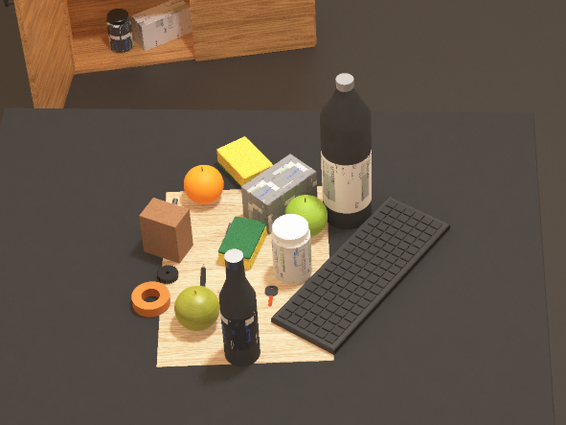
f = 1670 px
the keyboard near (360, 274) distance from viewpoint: 2.9 m
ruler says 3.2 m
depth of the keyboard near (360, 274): 3.2 m
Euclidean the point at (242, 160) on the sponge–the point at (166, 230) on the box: 0.3 m
